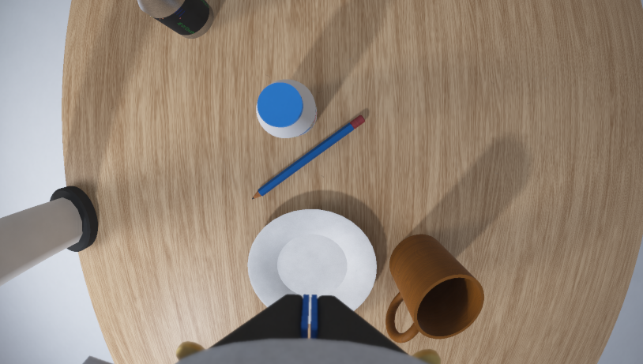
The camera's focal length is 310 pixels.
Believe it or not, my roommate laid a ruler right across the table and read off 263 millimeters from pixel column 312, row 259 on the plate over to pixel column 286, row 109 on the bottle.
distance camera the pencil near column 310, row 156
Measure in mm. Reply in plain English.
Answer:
The camera is separated from the pencil near column 310, row 156 by 427 millimeters.
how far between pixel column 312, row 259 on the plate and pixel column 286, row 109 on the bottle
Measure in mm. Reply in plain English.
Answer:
A string stretched from pixel column 312, row 259 on the plate to pixel column 286, row 109 on the bottle would measure 263 millimeters.
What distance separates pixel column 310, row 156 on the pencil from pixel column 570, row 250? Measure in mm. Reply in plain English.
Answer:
Pixel column 310, row 156 on the pencil and pixel column 570, row 250 are 552 millimeters apart.
